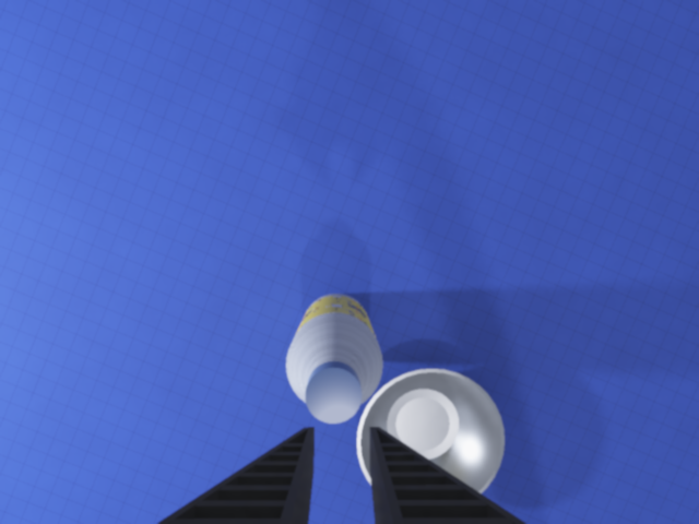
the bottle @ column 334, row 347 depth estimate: 263 millimetres
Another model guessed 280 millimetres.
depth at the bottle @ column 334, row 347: 263 millimetres
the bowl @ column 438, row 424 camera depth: 427 millimetres
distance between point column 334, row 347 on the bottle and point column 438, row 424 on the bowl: 218 millimetres
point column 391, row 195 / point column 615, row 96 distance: 234 millimetres
